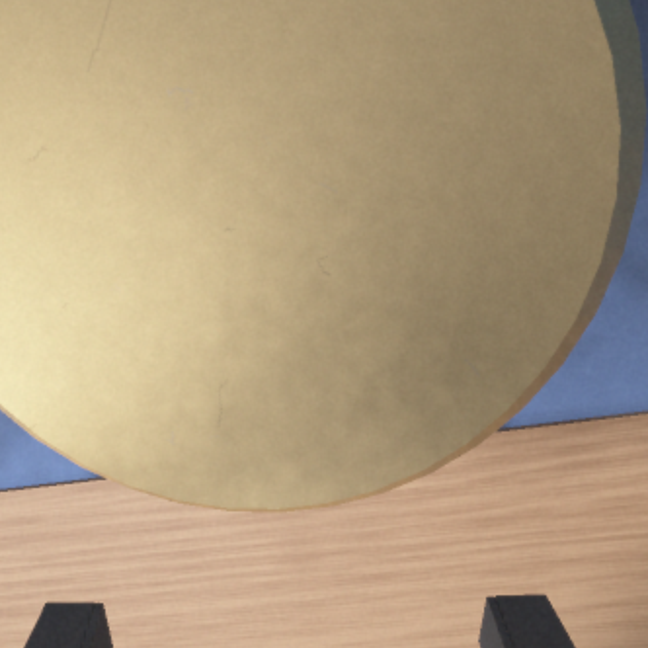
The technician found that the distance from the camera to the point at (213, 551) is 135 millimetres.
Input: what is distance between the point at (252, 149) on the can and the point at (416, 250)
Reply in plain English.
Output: In the real scene, the point at (252, 149) on the can and the point at (416, 250) are separated by 20 millimetres, point to point.
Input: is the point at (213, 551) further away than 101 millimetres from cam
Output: yes
